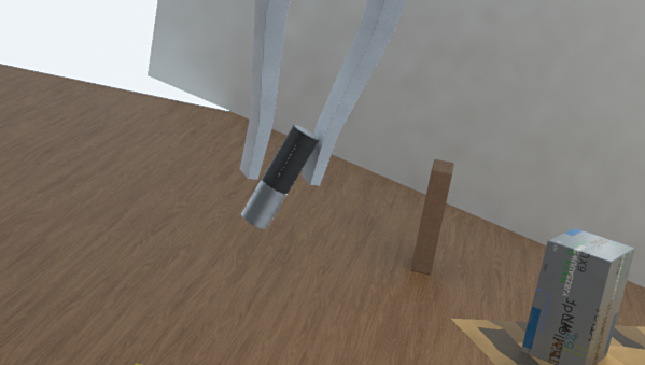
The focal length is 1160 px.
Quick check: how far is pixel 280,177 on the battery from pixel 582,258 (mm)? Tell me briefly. Approximately 647mm.
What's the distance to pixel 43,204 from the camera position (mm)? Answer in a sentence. It's roughly 3824mm from the lens.
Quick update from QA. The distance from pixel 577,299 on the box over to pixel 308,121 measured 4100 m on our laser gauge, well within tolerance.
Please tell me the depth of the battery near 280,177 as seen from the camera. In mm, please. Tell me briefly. Roughly 540mm.
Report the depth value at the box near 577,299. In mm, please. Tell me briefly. Around 1131mm.
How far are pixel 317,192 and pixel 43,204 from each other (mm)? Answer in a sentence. I'd say 1146mm.
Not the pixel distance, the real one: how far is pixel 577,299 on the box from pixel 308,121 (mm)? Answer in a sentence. 4100 m can't be right. It looks like about 4148mm.
